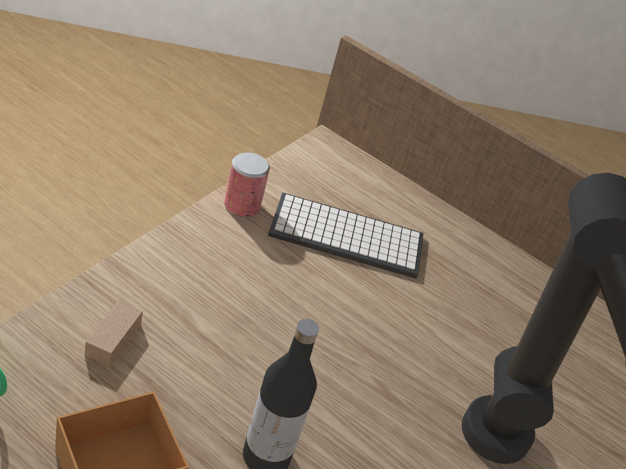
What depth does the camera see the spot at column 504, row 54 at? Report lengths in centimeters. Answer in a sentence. I'd estimate 371 cm.
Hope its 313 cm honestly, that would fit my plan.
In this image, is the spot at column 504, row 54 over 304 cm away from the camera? yes
